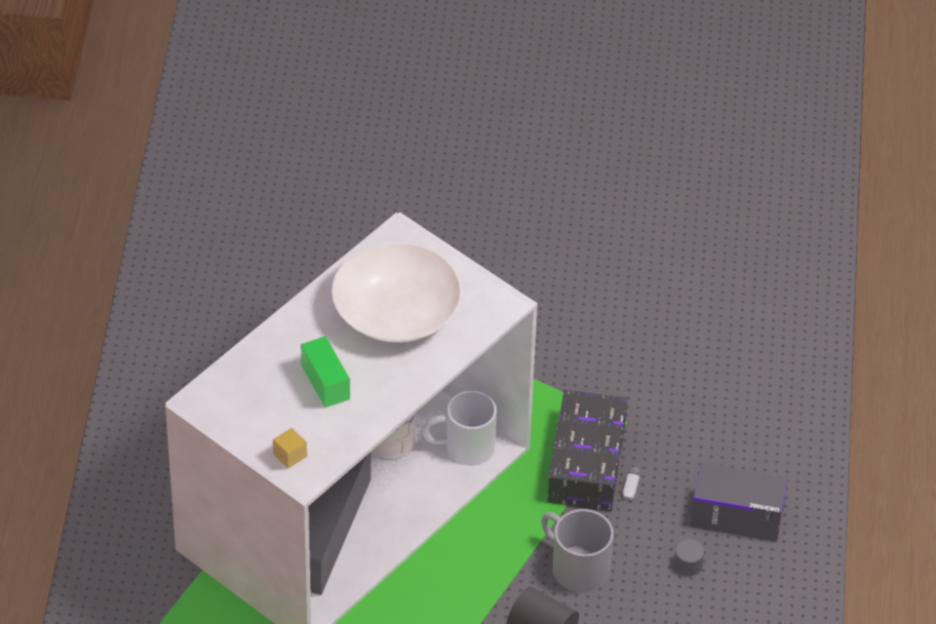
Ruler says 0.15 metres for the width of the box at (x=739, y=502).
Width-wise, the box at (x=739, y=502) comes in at 0.15 metres.
